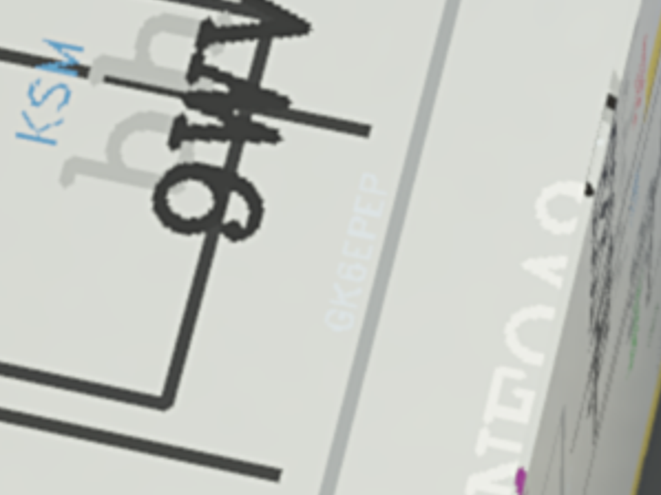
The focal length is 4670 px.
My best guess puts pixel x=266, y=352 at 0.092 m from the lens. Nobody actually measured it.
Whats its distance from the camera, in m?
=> 0.36 m
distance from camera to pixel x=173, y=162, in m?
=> 0.366 m
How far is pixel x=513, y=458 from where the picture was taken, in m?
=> 0.356 m
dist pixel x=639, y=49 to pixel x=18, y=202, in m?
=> 0.053 m
